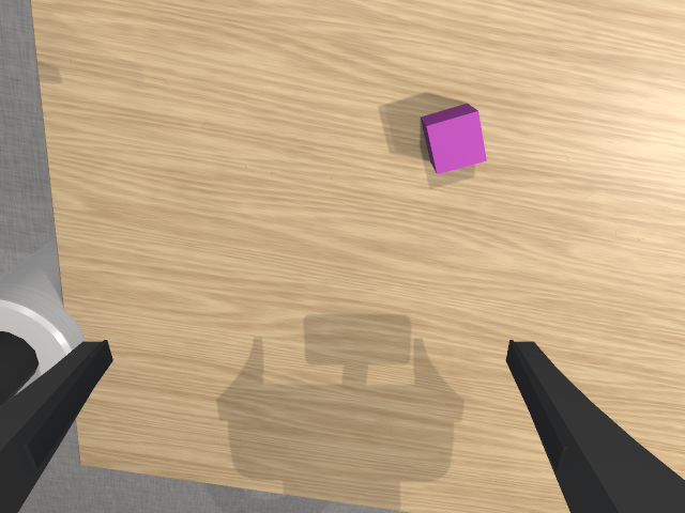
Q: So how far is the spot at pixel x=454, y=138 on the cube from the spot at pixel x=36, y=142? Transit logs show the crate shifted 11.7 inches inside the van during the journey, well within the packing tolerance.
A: About 41.8 inches.
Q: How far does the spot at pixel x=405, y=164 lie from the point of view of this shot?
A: About 10.9 inches.
